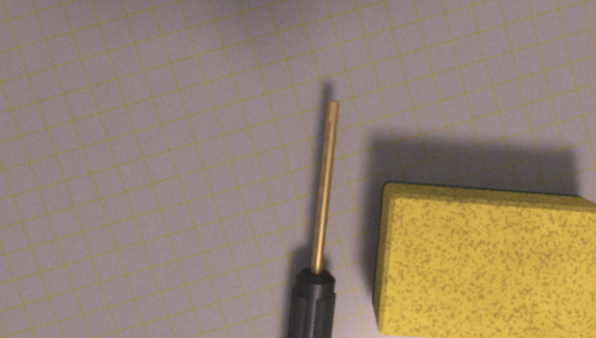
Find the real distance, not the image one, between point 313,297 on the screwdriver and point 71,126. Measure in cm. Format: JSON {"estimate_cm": 14.3}
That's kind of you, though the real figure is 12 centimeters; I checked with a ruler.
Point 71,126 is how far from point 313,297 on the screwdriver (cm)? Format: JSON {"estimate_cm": 12}
